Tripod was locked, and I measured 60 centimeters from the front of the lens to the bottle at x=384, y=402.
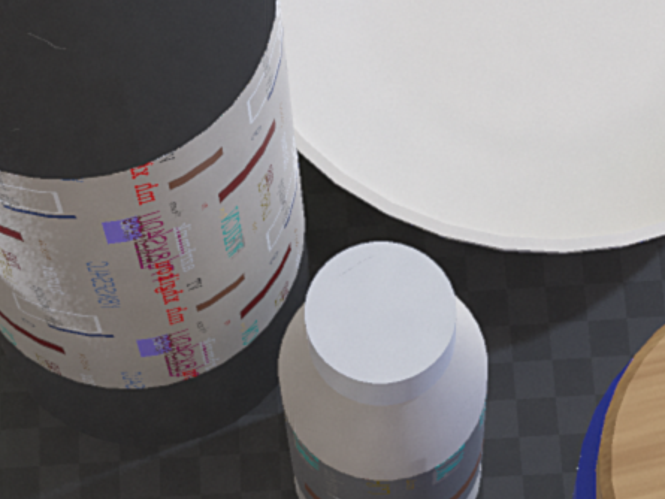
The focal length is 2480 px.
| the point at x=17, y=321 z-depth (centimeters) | 64.4 |
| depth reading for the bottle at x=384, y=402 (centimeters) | 60 |
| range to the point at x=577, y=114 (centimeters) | 74.2 |
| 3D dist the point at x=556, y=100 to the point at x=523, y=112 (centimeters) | 1.1 |
